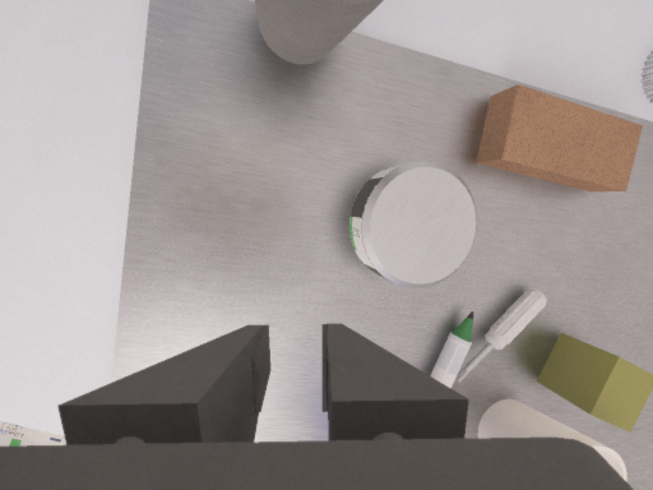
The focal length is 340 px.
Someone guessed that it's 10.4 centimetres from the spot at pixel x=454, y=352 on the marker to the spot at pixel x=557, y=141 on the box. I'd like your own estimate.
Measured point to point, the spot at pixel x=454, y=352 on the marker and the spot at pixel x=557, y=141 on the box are 17.4 centimetres apart.
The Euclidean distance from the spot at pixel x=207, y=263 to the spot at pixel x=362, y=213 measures 10.8 centimetres.
